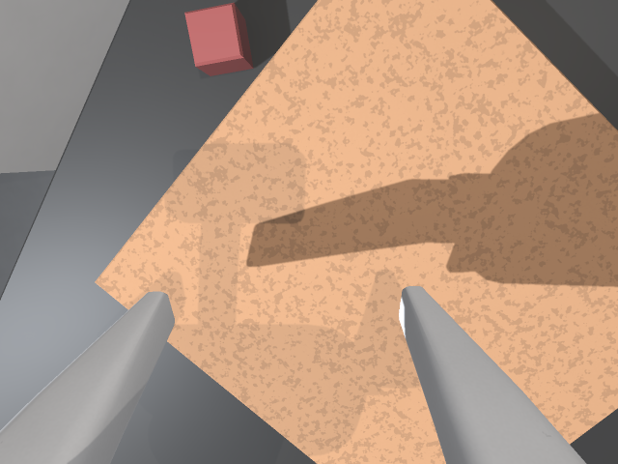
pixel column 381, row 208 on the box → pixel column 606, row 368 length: 0.121 metres
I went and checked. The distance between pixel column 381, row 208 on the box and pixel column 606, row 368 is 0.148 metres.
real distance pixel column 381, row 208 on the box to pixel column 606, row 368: 0.148 metres
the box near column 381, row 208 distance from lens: 0.181 metres
